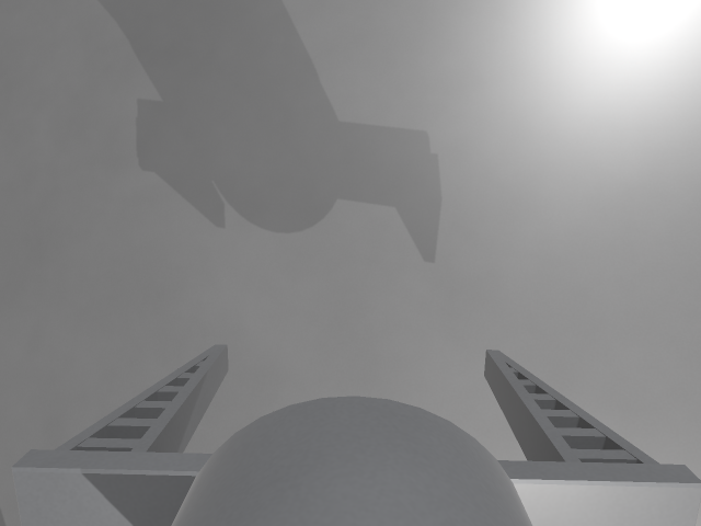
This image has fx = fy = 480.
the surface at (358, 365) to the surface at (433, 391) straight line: 34 millimeters.
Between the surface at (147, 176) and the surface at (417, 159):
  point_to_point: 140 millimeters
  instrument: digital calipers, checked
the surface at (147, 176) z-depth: 249 millimeters.
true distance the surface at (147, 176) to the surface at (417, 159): 140 millimeters.
